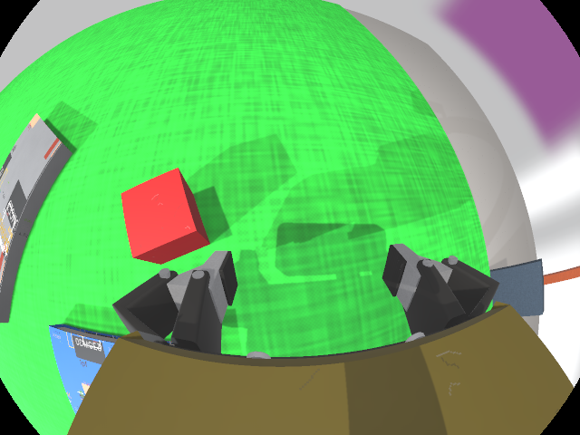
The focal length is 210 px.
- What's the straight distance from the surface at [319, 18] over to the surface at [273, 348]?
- 48.3 cm
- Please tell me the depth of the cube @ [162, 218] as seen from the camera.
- 8 cm
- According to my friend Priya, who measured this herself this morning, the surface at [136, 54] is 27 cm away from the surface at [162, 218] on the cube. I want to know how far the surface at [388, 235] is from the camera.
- 14.1 cm
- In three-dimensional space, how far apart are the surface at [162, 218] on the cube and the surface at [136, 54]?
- 27 cm
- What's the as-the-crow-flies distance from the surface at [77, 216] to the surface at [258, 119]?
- 16.6 cm
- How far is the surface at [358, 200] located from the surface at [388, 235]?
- 3.5 cm
